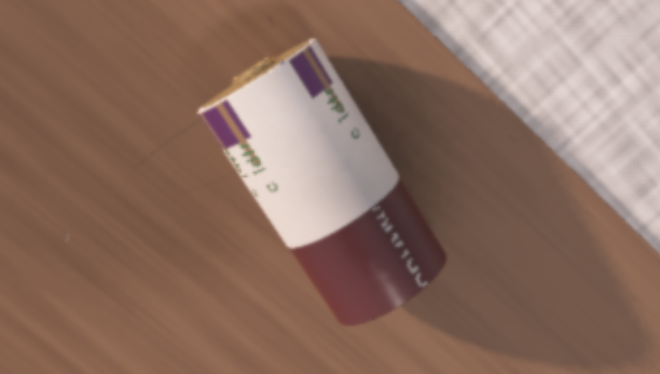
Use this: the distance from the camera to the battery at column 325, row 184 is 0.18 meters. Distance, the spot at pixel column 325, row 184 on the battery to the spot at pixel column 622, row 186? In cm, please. 6.9cm.
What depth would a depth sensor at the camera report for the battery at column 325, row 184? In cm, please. 18cm.
